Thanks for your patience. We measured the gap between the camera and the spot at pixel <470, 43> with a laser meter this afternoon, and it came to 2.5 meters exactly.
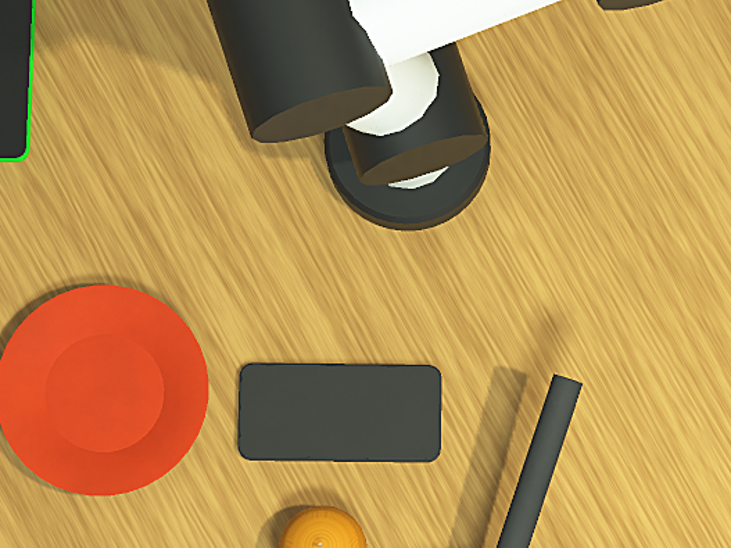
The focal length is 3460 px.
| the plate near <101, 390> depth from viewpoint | 2.5 meters. |
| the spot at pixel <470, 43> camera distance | 2.5 meters. |
